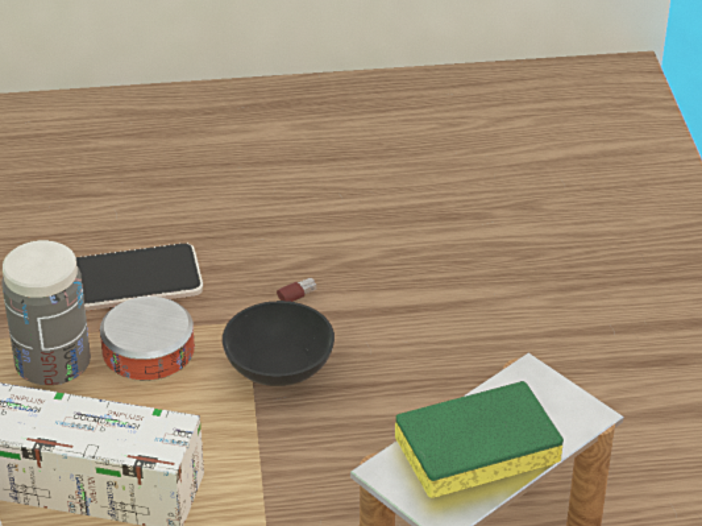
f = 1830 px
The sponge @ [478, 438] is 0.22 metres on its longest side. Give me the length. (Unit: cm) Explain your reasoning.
Real span = 22.0 cm, as given
No estimate is needed, so the answer is 22.0 cm.
